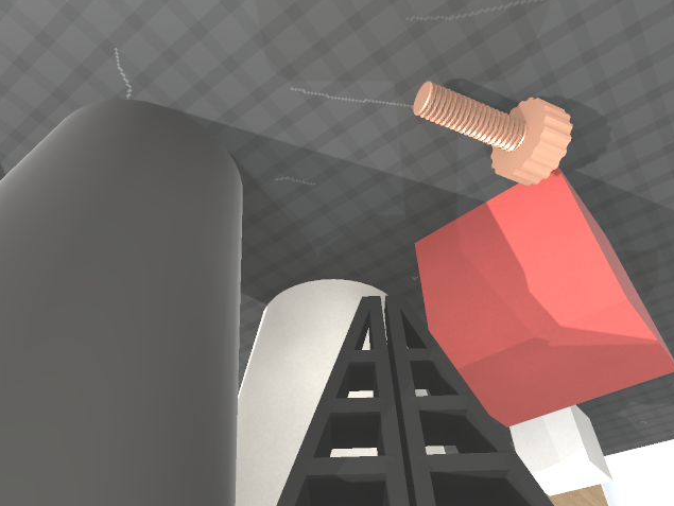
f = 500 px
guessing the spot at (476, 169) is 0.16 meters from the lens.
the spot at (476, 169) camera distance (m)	0.137
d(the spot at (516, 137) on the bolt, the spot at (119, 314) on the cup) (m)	0.09
